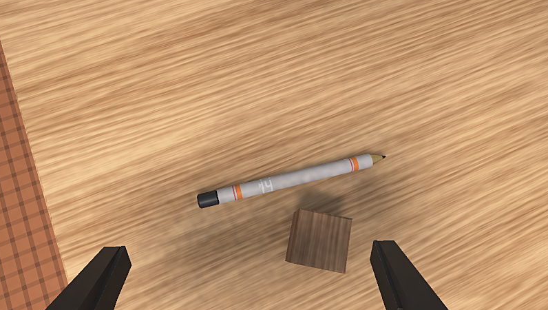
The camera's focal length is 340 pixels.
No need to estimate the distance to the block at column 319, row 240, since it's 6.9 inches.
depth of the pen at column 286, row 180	8 inches
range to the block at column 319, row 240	6.9 inches
